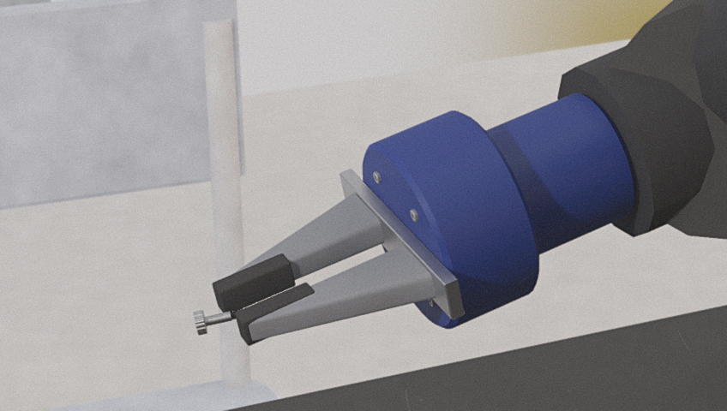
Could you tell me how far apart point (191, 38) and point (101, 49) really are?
3.3 in.
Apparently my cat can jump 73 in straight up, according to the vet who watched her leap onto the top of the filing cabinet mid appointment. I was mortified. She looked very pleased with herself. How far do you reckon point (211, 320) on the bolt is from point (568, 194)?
6 in.
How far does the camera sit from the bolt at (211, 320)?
32.8 in.
